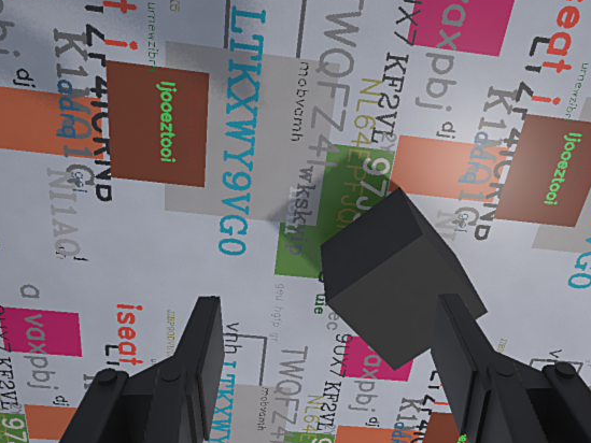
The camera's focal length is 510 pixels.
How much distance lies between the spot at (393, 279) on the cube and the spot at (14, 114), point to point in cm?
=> 20.4 cm.
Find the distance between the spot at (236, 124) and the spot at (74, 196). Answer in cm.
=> 9.7 cm.
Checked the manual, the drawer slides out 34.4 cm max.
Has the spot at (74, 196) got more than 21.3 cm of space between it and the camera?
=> Yes.
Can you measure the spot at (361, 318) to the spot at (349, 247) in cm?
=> 3.9 cm.
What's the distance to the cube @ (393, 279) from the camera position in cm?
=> 23.7 cm.
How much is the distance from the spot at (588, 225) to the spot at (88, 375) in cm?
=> 32.1 cm.
